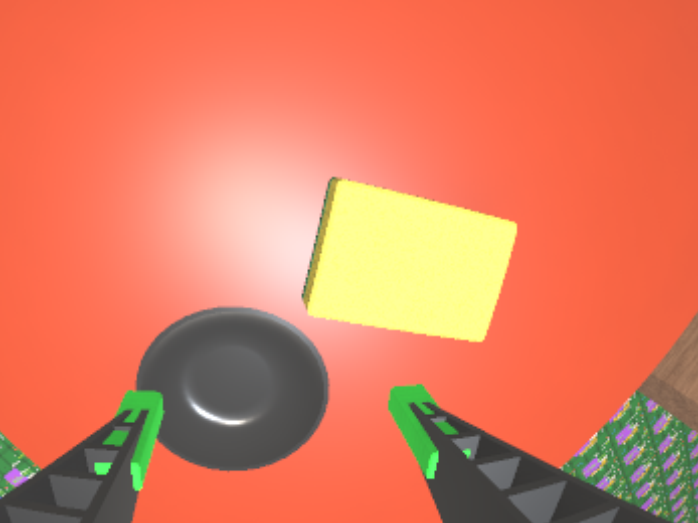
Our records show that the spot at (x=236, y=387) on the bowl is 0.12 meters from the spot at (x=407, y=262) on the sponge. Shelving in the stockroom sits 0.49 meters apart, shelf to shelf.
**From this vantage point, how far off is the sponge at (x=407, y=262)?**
around 0.238 meters

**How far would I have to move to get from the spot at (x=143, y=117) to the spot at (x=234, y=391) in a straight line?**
around 0.163 meters

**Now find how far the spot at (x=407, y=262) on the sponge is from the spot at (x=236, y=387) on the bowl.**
0.12 meters

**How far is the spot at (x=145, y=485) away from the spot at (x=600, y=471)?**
around 1.55 meters

